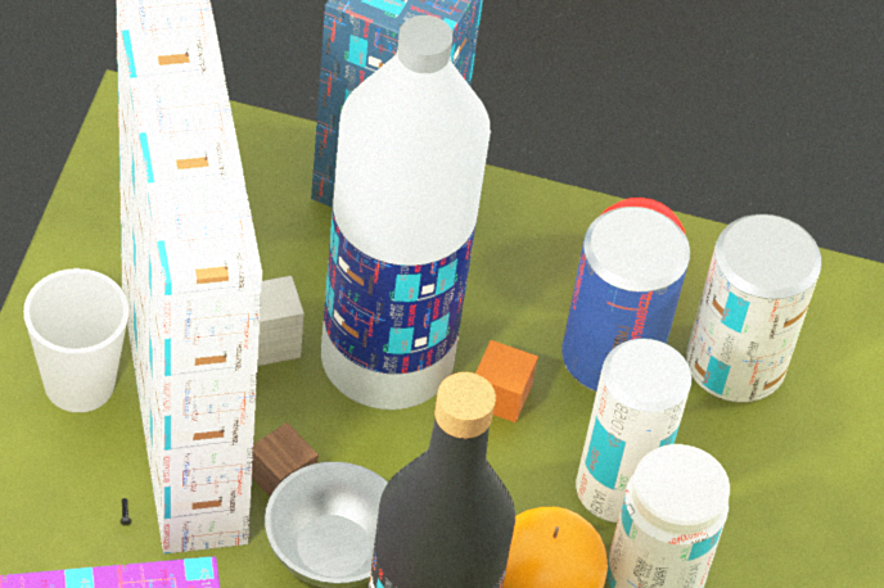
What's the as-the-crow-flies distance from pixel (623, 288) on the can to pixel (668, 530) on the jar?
Measured in 3D, the distance from pixel (623, 288) on the can to pixel (668, 530) on the jar is 0.17 meters.
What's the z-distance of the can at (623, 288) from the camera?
The depth of the can at (623, 288) is 1.7 meters.
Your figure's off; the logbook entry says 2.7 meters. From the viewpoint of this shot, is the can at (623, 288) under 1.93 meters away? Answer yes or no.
No
